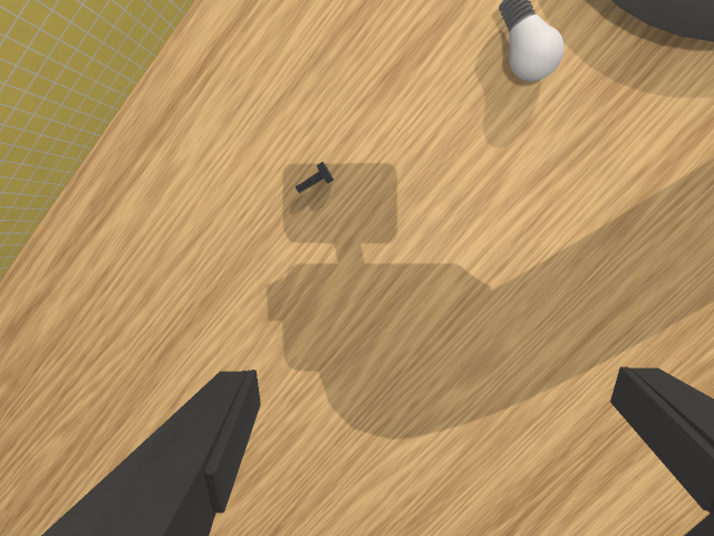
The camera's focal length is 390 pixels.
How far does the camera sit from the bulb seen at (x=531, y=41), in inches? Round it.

9 in

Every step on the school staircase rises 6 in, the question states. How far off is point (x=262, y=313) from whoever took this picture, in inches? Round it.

11 in

